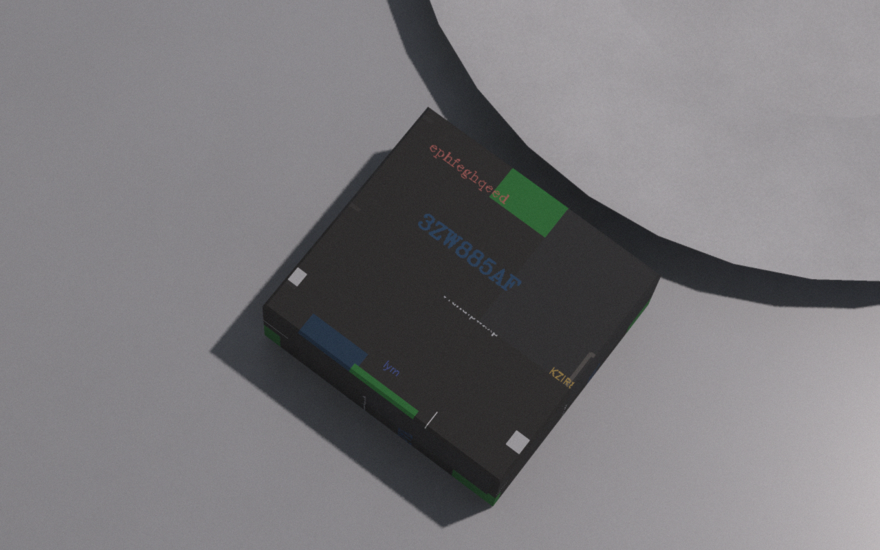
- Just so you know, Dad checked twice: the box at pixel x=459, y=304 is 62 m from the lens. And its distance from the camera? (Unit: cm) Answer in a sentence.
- About 62 cm, going by the photo. Is 62 m a typo?
